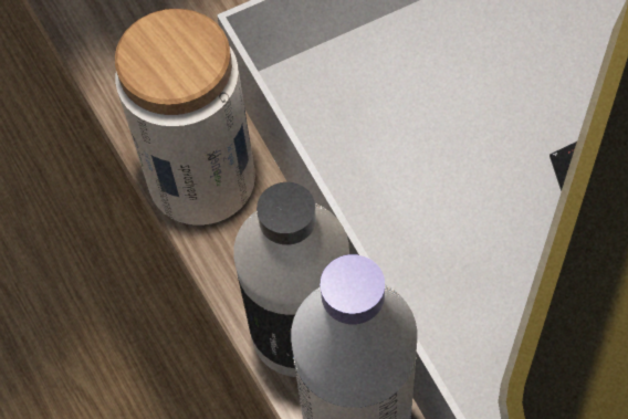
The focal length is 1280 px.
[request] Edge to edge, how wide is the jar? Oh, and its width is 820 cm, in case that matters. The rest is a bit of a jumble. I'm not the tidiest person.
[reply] I think there's been a mix-up: it looks like 6.7 cm, not 820 cm.
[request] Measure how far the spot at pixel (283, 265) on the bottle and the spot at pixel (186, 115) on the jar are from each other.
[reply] Somewhere around 11.1 cm.
